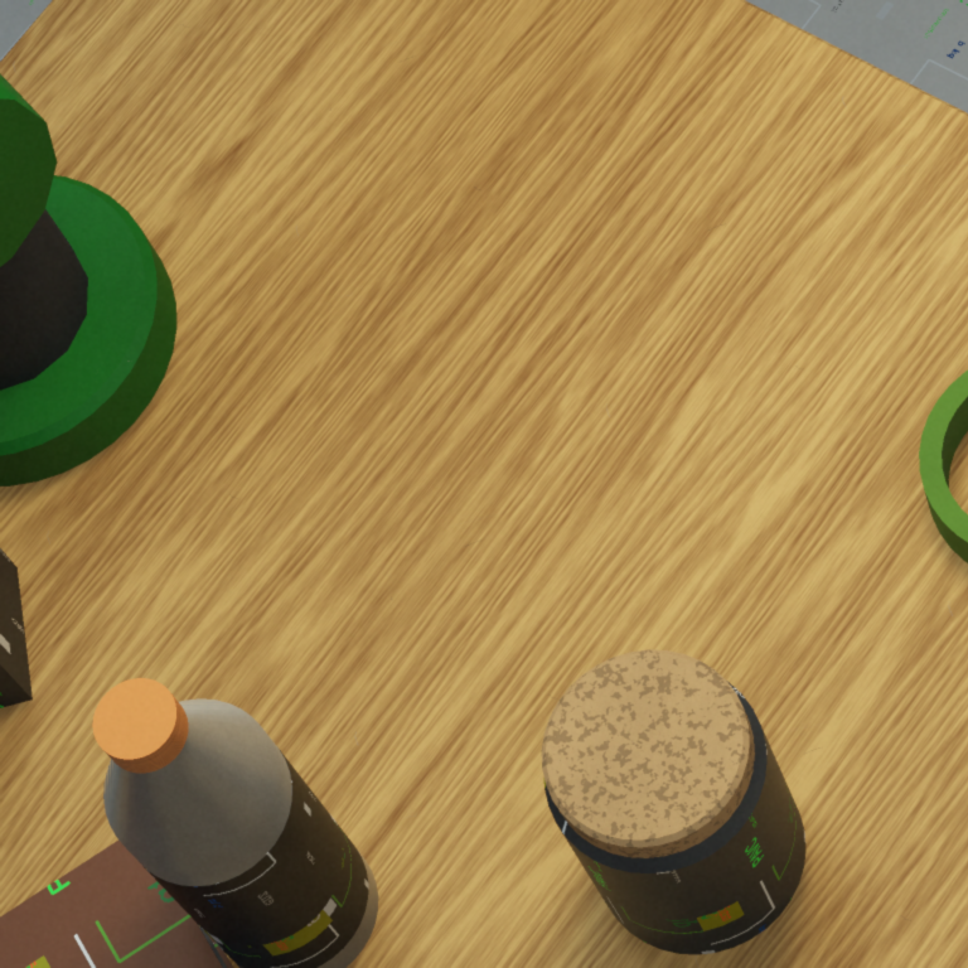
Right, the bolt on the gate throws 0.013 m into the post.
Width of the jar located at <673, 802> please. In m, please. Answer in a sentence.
Edge to edge, the jar located at <673, 802> spans 0.08 m.
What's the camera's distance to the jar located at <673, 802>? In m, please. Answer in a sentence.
The depth at the jar located at <673, 802> is 1.21 m.
